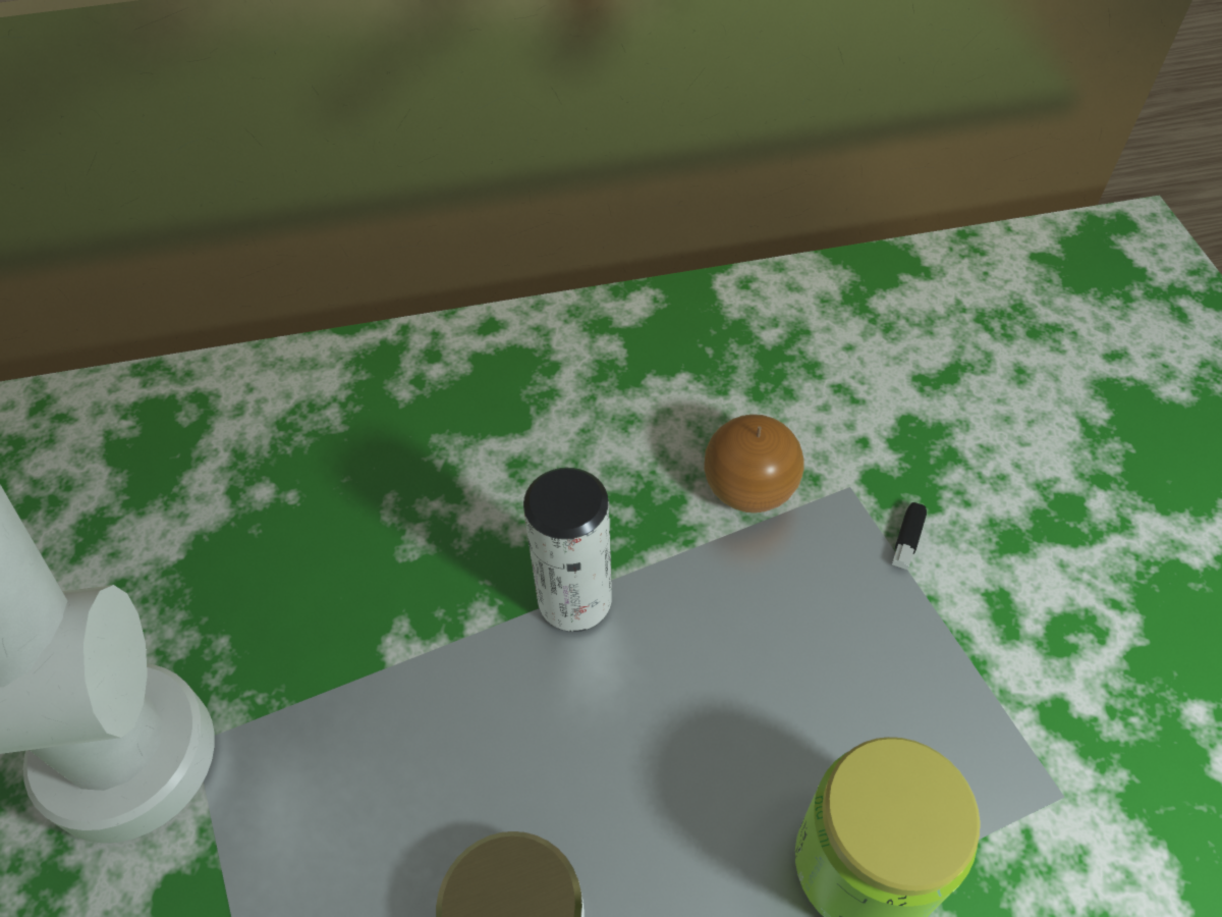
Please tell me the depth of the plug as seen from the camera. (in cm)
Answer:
76.5 centimetres
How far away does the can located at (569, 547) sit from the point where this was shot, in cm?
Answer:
64.2 centimetres
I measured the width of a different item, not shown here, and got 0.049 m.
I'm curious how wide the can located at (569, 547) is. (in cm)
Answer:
5 centimetres
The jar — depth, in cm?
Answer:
55 centimetres
